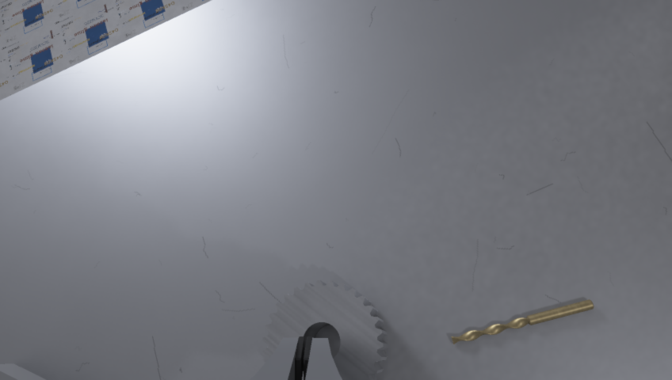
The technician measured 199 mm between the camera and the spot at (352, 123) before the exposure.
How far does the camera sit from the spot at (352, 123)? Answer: 199 mm
